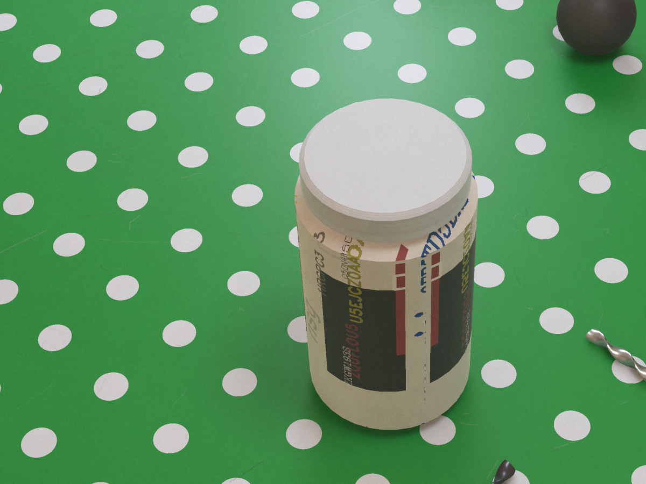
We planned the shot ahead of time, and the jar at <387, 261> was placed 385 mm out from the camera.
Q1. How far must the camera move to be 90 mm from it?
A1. 295 mm

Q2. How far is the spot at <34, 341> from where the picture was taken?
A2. 481 mm

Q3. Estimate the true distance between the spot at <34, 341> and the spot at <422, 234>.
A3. 163 mm

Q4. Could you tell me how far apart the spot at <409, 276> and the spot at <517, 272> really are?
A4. 110 mm

